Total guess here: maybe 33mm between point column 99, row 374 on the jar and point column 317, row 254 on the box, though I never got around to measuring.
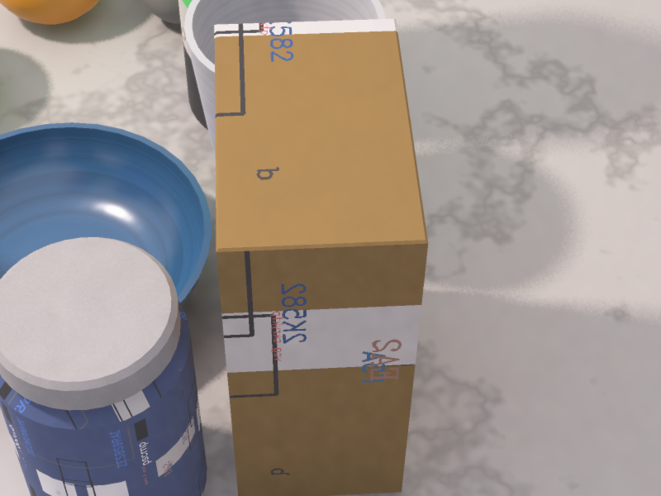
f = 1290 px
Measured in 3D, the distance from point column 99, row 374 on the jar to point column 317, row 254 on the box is 78mm.
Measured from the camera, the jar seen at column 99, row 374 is 400mm away.
